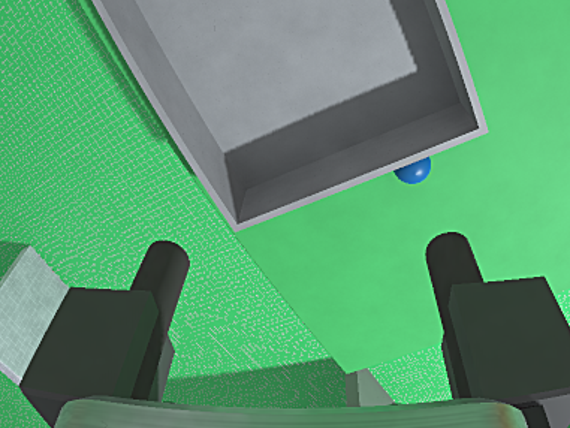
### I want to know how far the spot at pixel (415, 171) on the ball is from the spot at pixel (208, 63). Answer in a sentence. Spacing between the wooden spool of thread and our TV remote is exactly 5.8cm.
My estimate is 24.5cm.

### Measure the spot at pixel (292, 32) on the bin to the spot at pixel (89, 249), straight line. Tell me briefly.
Close to 126.2cm.

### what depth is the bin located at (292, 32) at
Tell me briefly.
44.1cm.

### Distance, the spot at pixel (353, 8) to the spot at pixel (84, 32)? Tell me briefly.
~90.7cm

